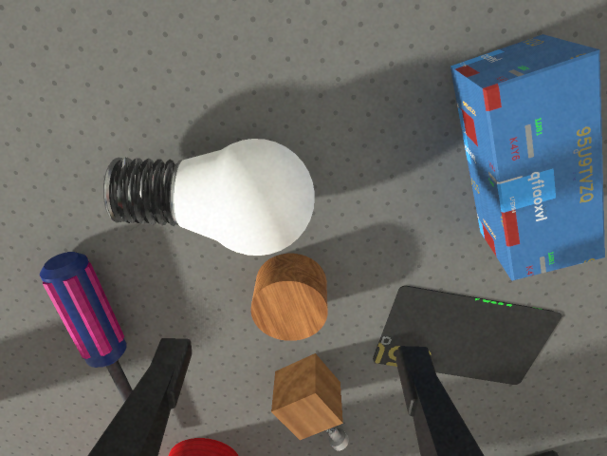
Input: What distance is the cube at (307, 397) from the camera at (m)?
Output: 0.223
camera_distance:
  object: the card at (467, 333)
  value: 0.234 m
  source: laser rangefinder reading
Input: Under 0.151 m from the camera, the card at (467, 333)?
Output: No.
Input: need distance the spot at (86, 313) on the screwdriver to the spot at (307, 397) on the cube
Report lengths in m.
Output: 0.113
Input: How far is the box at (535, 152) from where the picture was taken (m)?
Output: 0.145
